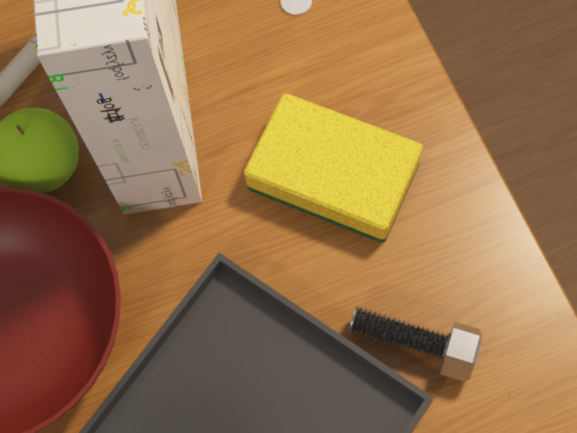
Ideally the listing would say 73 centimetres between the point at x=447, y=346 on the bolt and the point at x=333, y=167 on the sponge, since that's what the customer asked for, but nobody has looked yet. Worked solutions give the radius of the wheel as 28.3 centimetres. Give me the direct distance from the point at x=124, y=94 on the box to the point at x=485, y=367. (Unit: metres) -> 0.29 metres
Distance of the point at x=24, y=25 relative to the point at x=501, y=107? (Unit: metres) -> 1.114 metres
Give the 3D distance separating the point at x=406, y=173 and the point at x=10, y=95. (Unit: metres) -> 0.296 metres
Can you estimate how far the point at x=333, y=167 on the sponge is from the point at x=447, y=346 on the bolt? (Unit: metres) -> 0.142 metres
